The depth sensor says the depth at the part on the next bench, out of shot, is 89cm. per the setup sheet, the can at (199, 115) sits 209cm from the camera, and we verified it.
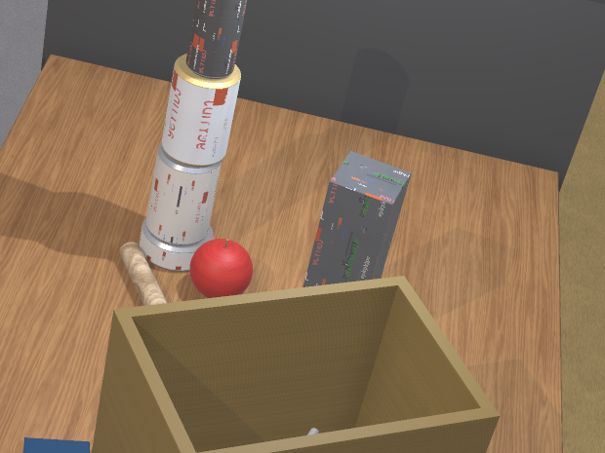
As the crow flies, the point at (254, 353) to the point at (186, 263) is 42cm.
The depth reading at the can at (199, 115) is 209cm.
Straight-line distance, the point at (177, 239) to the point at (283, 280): 18cm.
